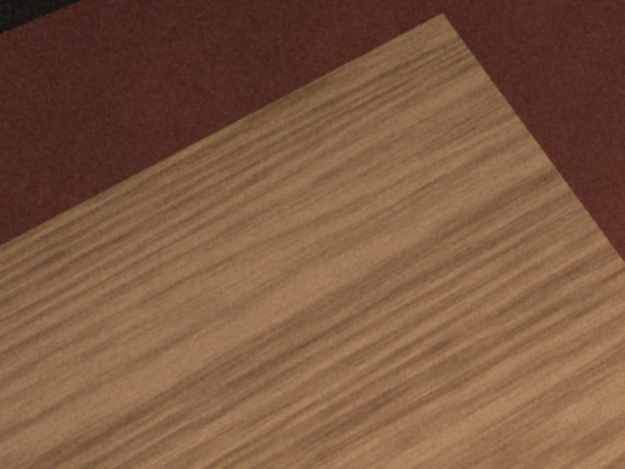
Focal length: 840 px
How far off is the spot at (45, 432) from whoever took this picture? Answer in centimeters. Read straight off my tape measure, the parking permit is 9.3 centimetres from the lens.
The depth of the spot at (45, 432) is 34 centimetres.
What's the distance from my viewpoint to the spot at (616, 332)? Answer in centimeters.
The range from the camera to the spot at (616, 332) is 33 centimetres.
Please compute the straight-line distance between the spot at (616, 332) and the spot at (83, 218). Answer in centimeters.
Measured in 3D, the distance from the spot at (616, 332) to the spot at (83, 218) is 23.1 centimetres.
